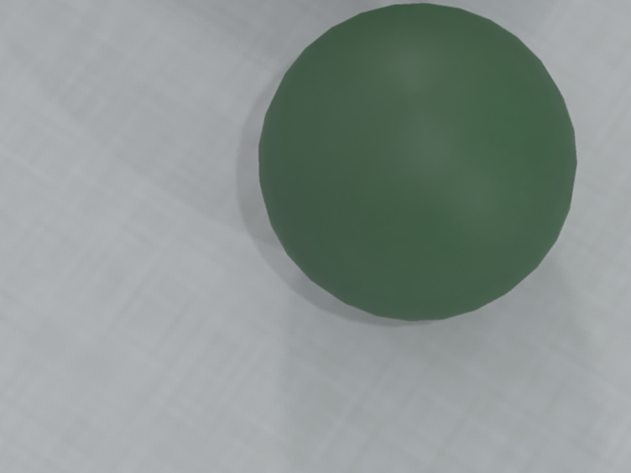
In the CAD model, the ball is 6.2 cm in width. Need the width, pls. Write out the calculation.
Real span ≈ 6.2 cm (your figure)
Answer: 6.2 cm
